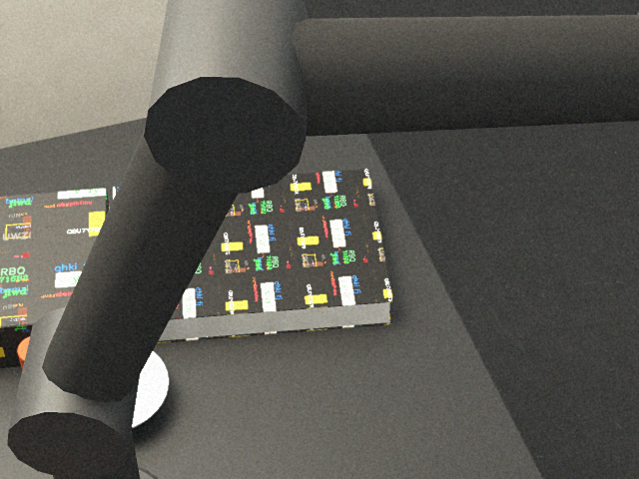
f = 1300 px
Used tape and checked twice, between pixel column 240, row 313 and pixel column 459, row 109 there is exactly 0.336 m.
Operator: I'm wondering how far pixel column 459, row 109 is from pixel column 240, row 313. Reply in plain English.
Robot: I get 0.336 m.
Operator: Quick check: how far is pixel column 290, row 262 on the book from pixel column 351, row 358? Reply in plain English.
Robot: I get 0.072 m.
